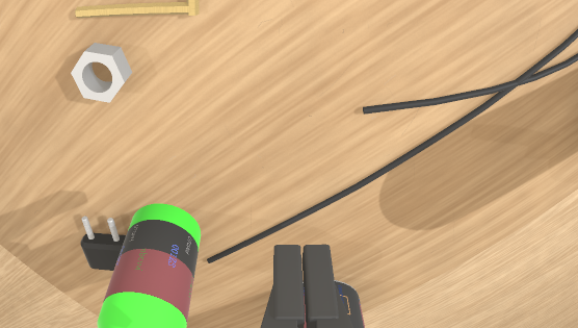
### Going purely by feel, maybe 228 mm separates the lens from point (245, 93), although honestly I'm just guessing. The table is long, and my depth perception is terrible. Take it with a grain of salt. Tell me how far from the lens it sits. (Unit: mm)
202 mm

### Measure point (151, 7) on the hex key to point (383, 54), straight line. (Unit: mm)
116 mm

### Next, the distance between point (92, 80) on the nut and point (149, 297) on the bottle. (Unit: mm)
114 mm

